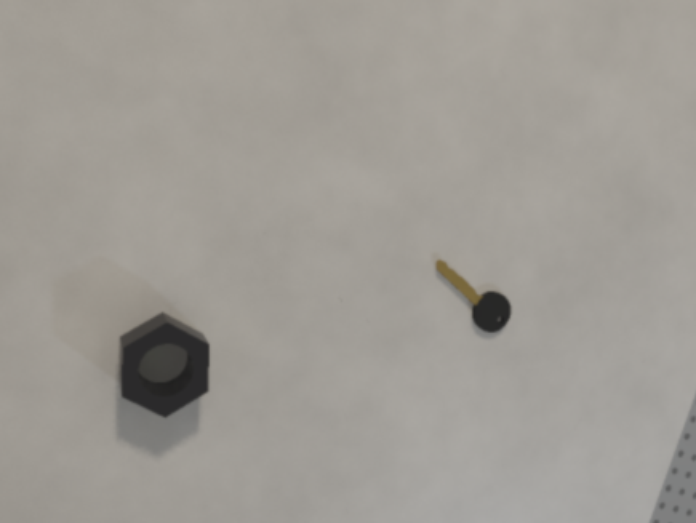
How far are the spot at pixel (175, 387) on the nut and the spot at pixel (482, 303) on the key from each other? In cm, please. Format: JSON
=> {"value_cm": 16.6}
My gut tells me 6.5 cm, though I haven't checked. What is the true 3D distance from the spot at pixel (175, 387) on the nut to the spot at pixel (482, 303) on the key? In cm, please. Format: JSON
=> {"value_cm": 16.6}
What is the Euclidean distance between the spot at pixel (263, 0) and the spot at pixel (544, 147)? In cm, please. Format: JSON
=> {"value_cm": 16.9}
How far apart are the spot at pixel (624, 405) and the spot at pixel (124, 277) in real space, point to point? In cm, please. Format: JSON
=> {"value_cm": 29.7}
